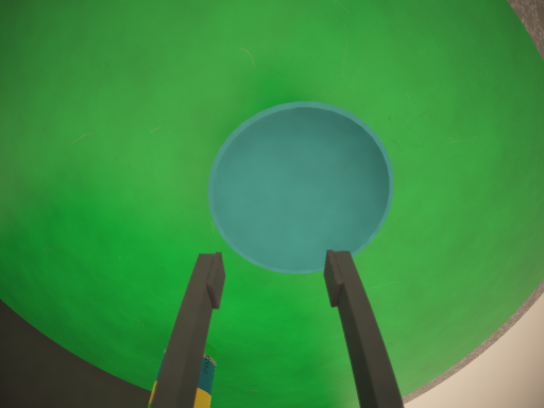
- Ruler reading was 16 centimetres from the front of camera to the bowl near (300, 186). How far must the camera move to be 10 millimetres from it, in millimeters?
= 150
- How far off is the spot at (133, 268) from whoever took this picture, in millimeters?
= 200
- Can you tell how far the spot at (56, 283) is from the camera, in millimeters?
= 220
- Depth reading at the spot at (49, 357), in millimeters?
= 280
